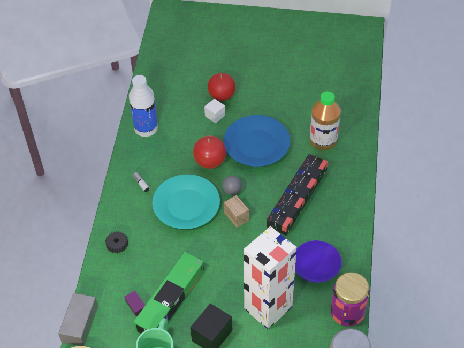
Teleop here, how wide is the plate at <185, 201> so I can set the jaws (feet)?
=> I'd estimate 0.5ft.
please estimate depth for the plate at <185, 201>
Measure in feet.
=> Approximately 6.5ft.
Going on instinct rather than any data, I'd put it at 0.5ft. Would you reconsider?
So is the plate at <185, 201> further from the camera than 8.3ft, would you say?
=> nope
